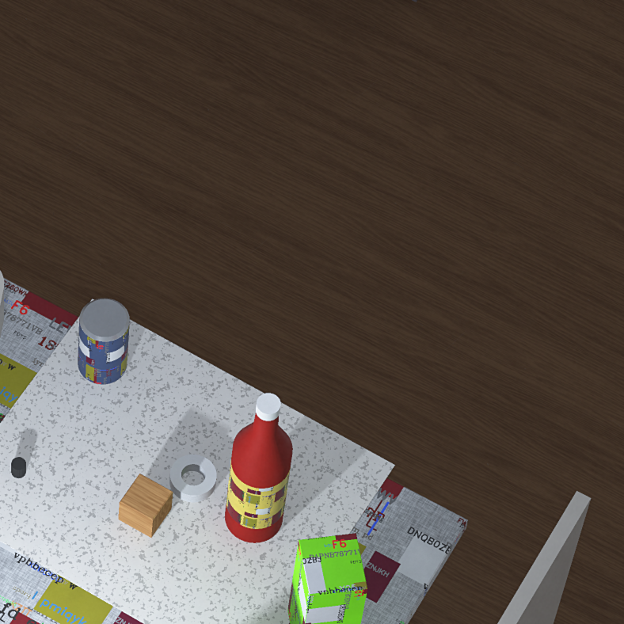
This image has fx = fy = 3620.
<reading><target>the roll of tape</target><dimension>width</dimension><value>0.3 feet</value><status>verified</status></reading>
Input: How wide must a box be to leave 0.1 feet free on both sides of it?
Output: 0.5 feet
